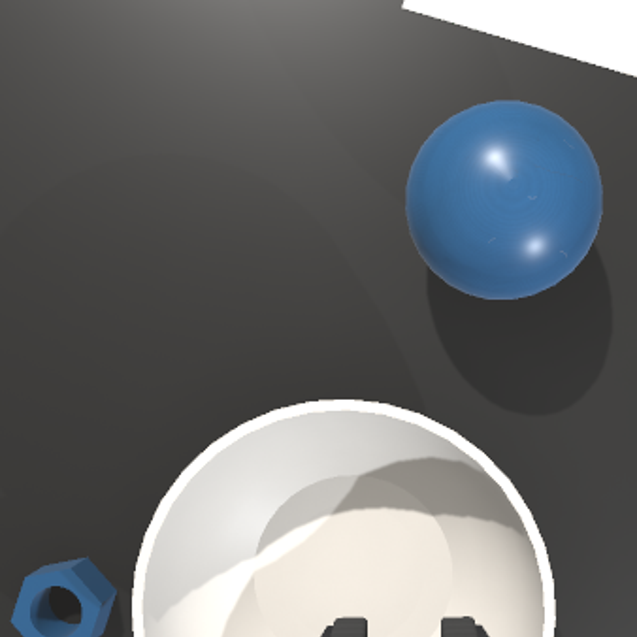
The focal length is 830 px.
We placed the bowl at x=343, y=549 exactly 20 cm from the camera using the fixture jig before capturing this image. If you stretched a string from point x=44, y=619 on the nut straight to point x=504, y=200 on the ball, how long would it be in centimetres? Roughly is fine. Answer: 15 cm.
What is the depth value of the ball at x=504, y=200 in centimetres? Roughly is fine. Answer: 16 cm.
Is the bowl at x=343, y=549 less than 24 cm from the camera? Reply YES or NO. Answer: YES.
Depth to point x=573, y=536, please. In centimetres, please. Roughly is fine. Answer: 20 cm.
